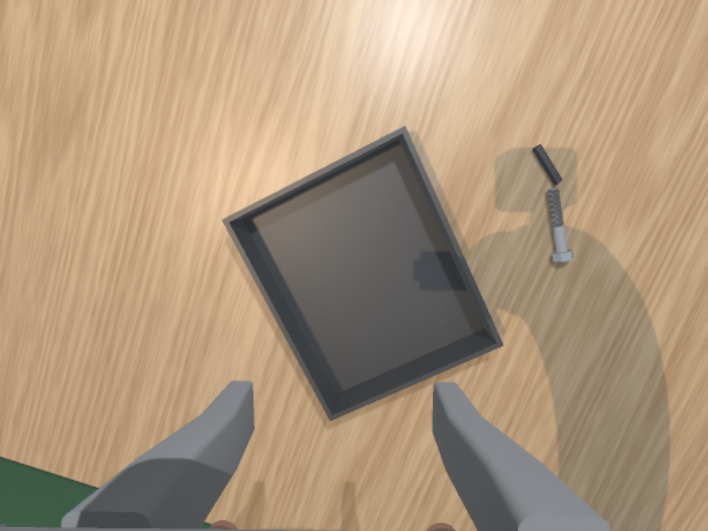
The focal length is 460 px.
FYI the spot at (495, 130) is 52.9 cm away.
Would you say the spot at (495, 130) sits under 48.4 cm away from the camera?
No
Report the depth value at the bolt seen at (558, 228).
~52.9 cm
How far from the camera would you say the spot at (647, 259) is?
~54.9 cm
